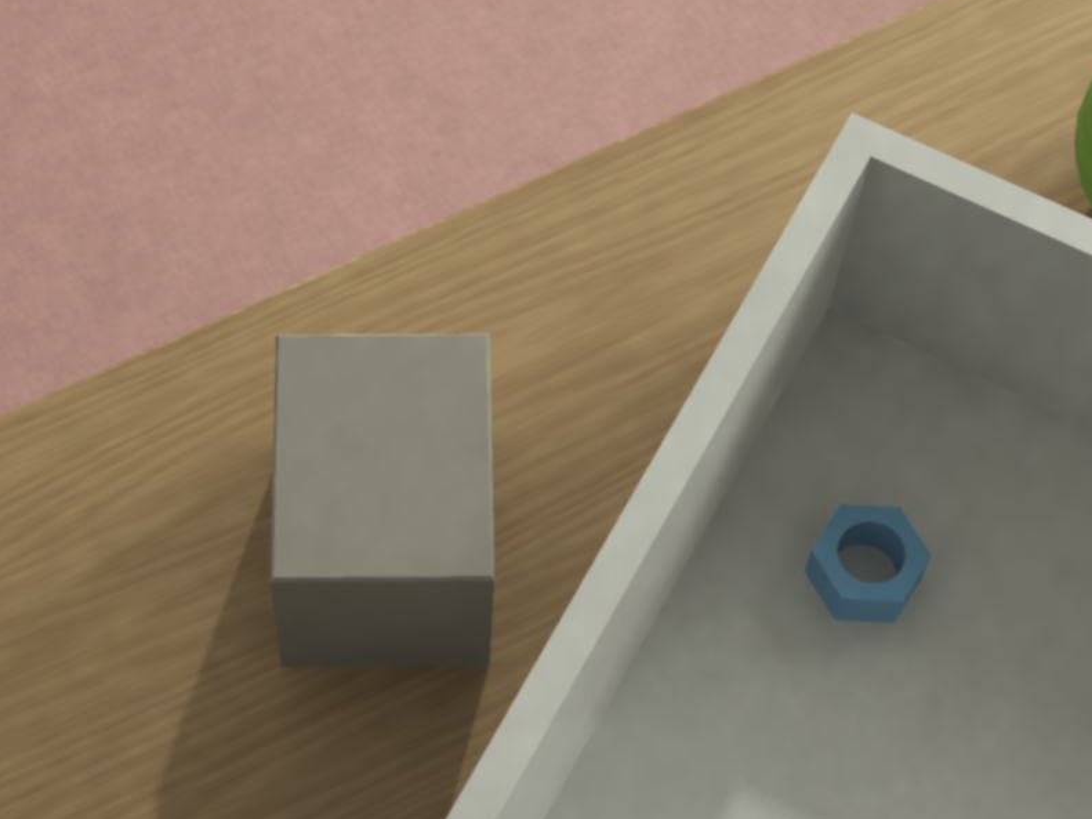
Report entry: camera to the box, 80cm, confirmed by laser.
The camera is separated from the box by 80cm.
